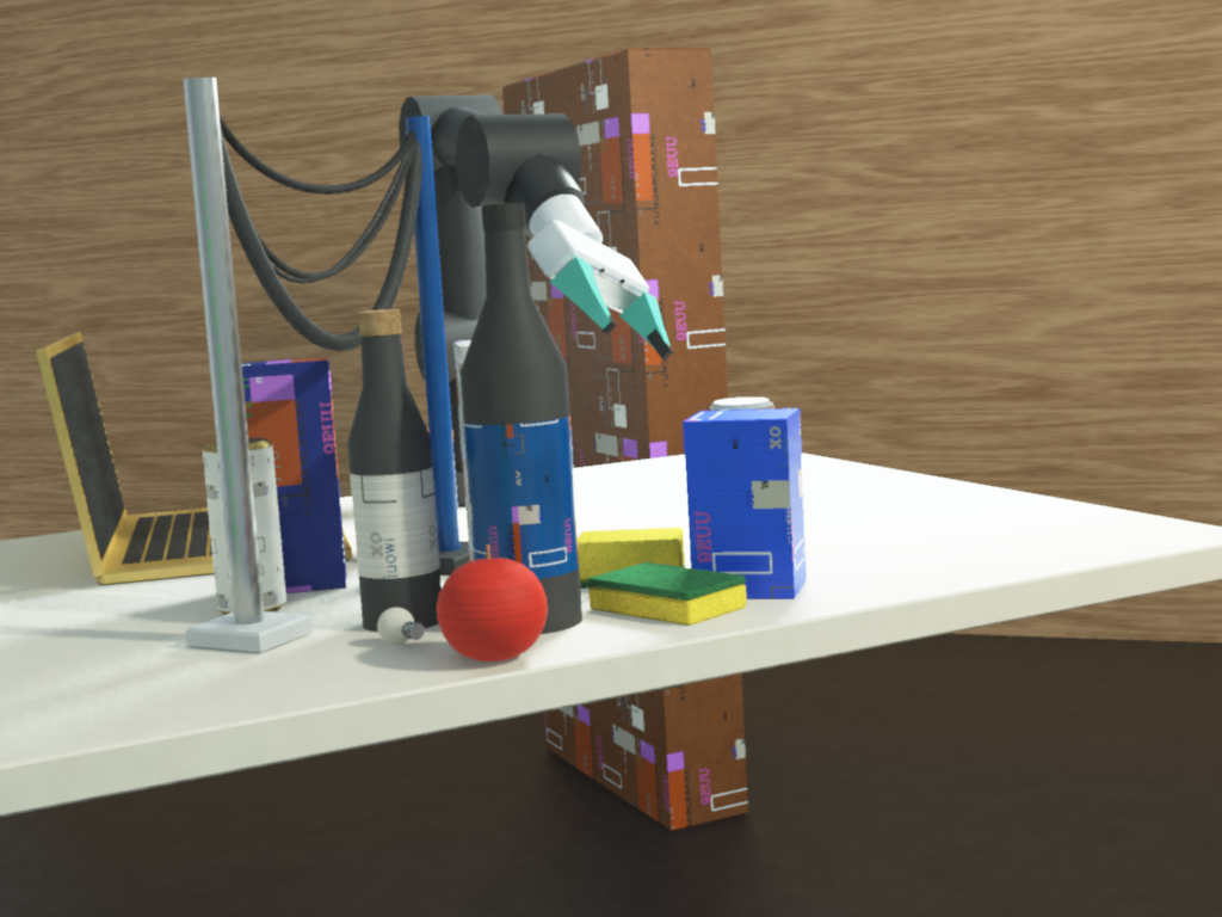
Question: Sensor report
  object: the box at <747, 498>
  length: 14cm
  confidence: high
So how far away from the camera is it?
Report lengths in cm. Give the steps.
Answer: Real size = 14.0 cm (as stated)
Edge pixels: (741, 411), (749, 598)
Size in pixels = √((749 − 741)² + (598 − 411)²) = 187 px
Focal length ≈ 1590 px
Depth = focal length × real size ÷ size in pixels = 1590 × 14.0 ÷ 187 = 119.0 cm
